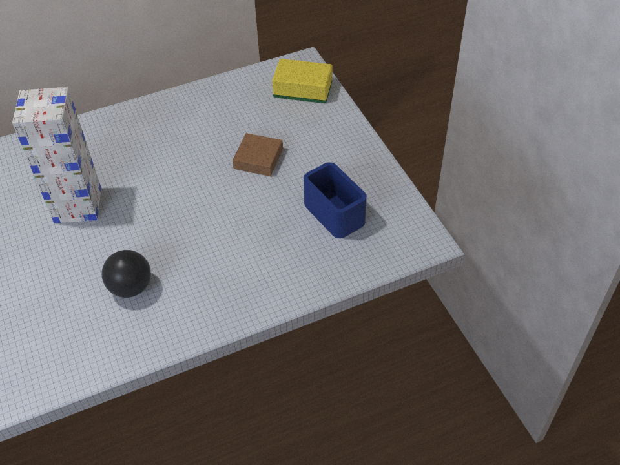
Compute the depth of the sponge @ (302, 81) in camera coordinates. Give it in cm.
134.2 cm

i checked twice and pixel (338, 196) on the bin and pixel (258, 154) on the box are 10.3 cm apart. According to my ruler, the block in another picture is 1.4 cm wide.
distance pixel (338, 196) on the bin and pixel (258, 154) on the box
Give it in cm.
10.3 cm

